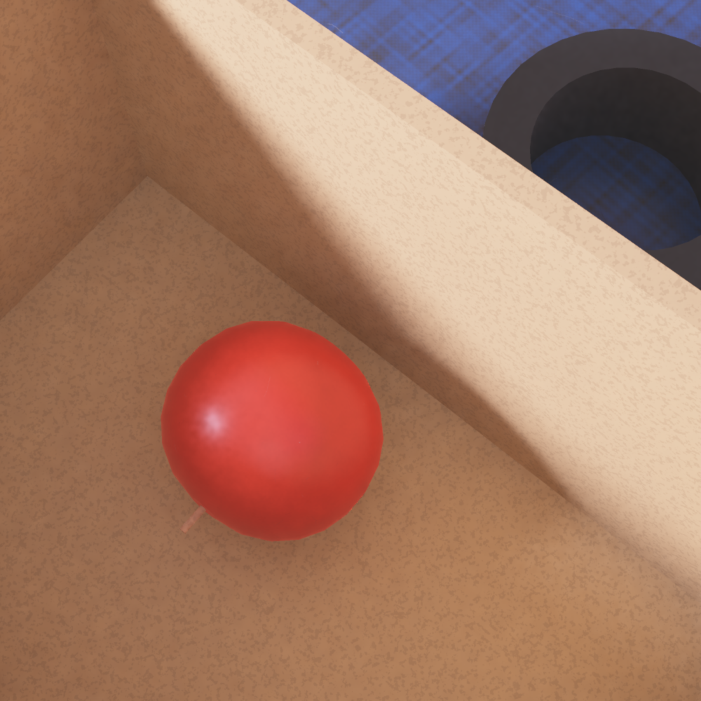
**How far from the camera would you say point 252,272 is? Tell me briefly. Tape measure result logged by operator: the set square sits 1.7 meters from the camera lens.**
0.46 meters.

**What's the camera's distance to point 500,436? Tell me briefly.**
Looks like 0.42 meters.

